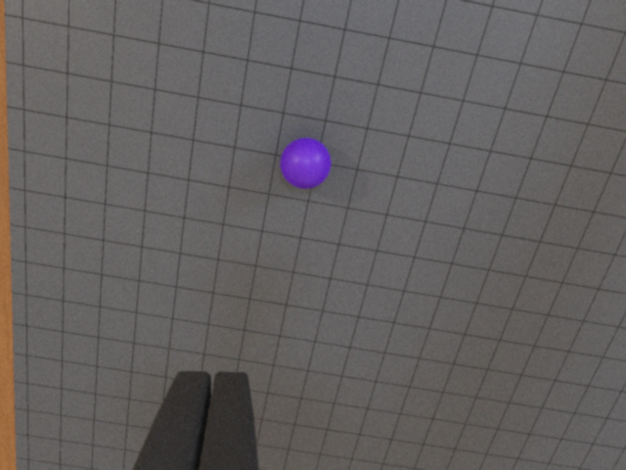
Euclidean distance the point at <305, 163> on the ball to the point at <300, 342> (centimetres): 13
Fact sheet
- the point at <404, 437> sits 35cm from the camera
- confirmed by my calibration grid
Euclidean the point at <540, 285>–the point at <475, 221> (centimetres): 6
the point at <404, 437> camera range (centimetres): 35
